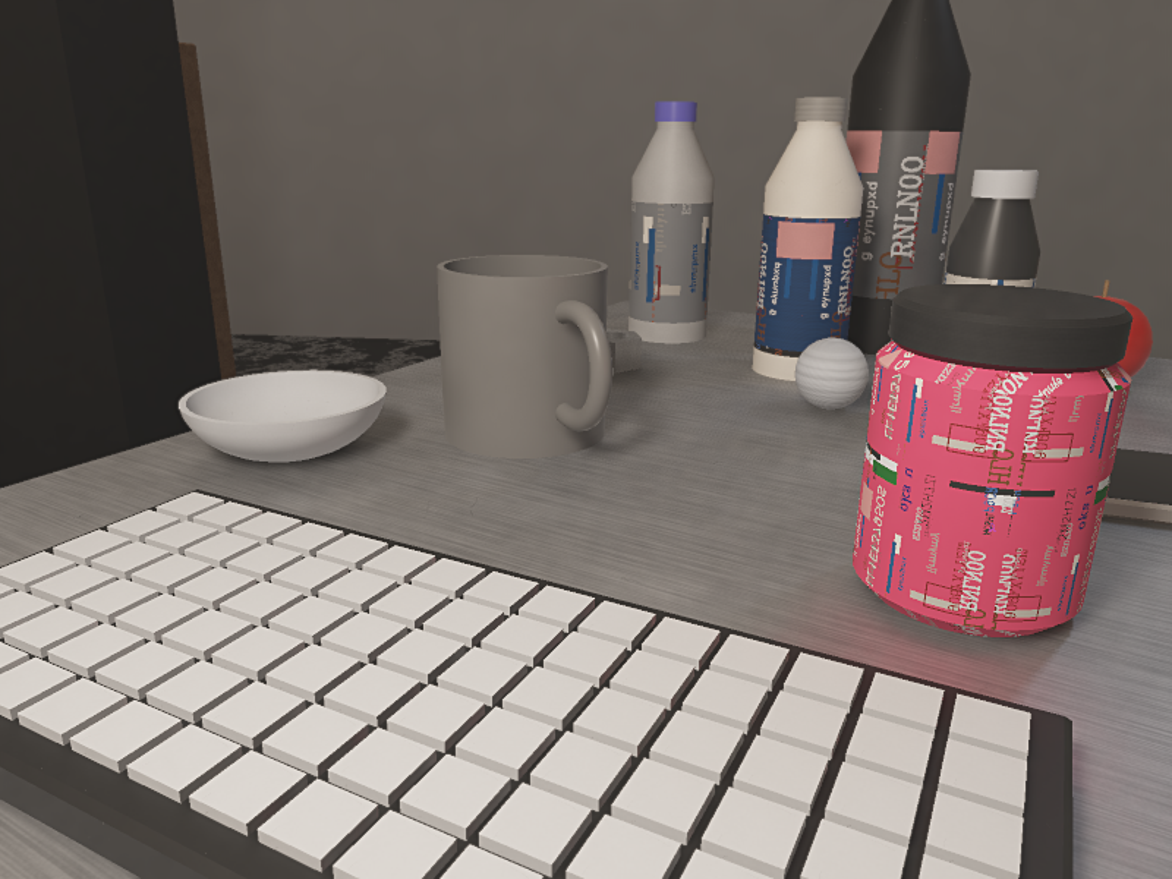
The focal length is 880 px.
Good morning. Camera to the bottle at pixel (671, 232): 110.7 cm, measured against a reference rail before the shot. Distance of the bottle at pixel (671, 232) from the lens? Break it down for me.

Depth = 110.7 cm (as stated)
Answer: 110.7 cm
